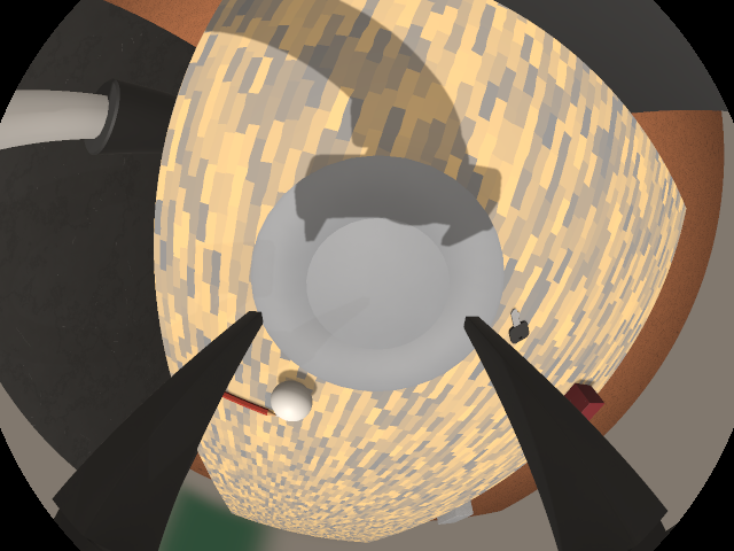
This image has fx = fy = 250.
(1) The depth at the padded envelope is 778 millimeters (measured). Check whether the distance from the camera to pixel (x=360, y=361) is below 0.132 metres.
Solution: No
